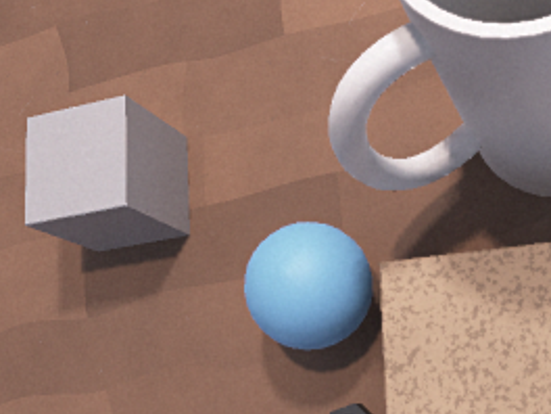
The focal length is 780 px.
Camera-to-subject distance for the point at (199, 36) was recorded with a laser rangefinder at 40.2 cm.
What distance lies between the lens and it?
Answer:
40.2 cm.
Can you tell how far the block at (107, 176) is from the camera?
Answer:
33.8 cm.
